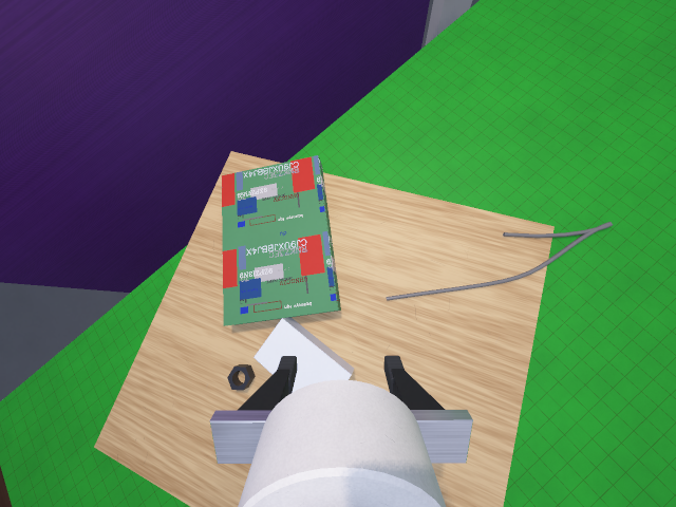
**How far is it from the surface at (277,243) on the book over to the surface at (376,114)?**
24.4 cm

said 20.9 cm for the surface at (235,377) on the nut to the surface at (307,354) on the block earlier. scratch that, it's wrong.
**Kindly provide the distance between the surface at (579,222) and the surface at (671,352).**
15.4 cm

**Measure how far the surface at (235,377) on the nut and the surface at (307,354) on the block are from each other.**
10.7 cm

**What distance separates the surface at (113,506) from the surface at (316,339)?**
31.5 cm

